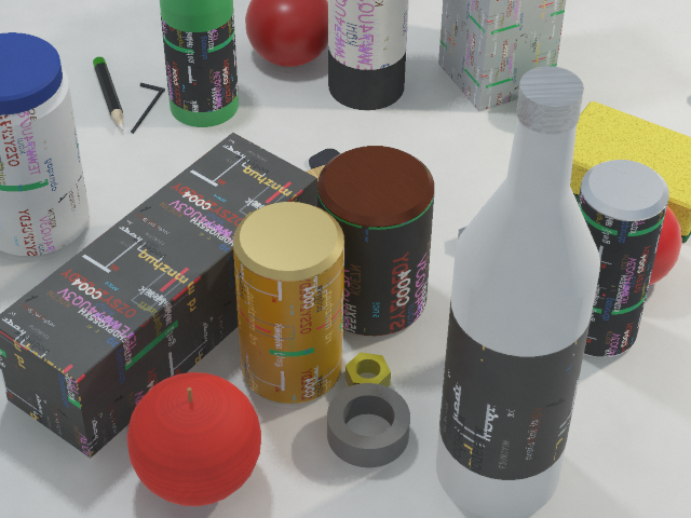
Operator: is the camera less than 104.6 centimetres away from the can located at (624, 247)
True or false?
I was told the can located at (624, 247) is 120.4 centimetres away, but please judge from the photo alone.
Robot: true
